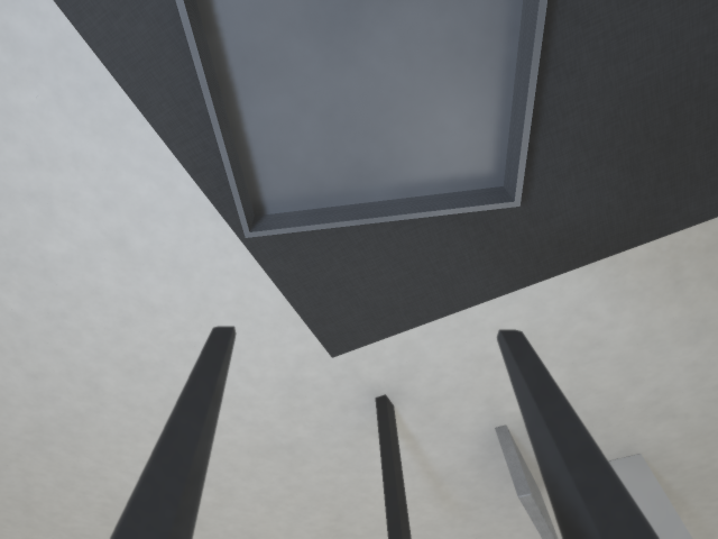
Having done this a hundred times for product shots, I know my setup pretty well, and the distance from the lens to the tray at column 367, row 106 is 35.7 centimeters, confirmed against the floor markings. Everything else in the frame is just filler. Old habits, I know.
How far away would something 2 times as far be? Going by the figure you gave, it's 71.4 centimeters.
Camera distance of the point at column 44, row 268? Depth: 123.1 centimeters.
